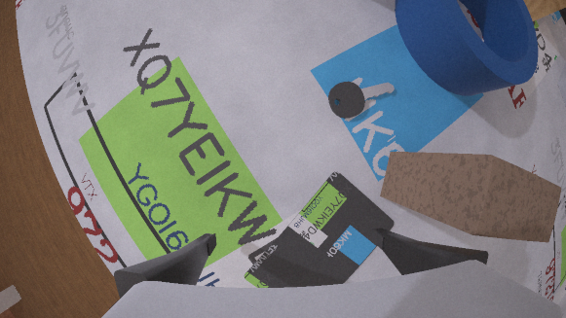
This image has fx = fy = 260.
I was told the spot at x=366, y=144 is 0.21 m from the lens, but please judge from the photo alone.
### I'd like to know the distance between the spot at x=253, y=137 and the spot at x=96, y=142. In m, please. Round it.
Somewhere around 0.1 m.

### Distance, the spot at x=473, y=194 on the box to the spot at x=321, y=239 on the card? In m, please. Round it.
0.09 m

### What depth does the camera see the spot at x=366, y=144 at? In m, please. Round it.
Its depth is about 0.15 m.

